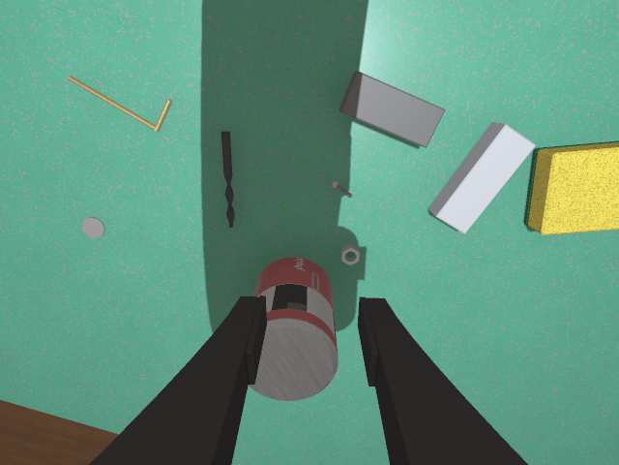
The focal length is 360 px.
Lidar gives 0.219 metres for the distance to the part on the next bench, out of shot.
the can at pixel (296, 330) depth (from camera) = 0.246 metres
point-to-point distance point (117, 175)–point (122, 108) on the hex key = 0.06 metres
